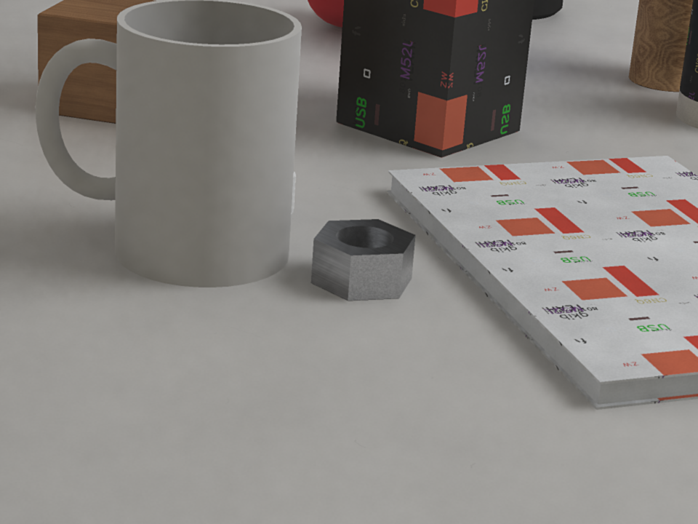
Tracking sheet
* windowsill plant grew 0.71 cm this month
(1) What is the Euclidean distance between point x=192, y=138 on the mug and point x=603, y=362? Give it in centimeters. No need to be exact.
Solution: 18
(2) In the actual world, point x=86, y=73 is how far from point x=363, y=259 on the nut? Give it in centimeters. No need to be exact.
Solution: 26
